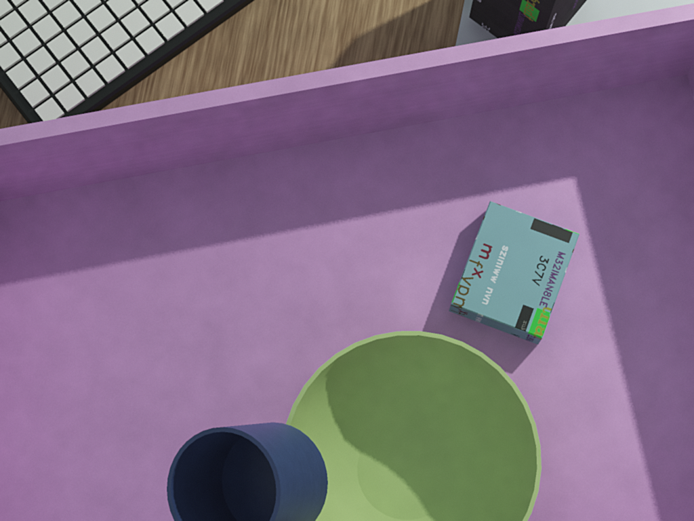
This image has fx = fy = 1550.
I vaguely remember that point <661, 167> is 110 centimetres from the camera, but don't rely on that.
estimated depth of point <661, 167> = 118.7 centimetres
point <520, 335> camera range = 114.3 centimetres
